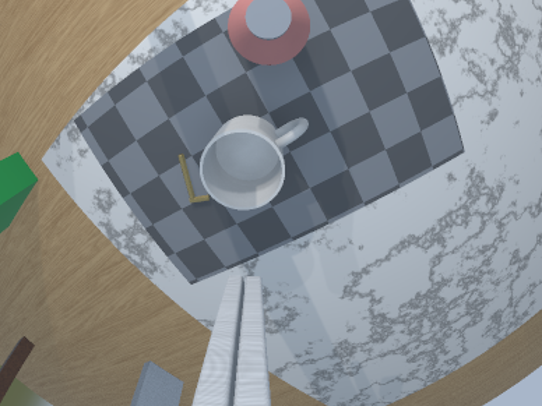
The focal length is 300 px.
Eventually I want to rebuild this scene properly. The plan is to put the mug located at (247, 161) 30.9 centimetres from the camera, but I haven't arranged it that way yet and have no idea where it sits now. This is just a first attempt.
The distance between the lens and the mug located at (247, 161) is 35.9 centimetres.
